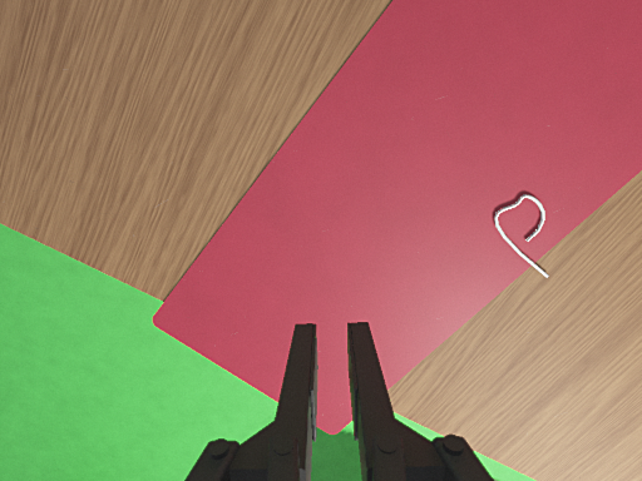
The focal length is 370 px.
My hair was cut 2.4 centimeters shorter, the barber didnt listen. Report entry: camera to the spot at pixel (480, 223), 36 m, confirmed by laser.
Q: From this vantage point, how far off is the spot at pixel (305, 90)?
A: 31.9 centimeters
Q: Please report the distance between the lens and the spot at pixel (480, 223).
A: That 36 m doesn't fit this picture. I'd estimate 36 centimeters.
